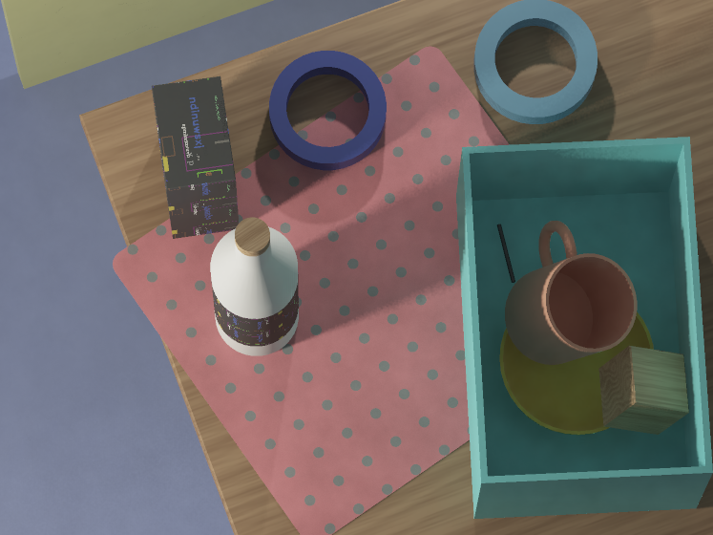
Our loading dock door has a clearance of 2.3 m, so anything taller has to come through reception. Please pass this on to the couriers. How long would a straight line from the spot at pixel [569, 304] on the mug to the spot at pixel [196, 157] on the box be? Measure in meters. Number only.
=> 0.4
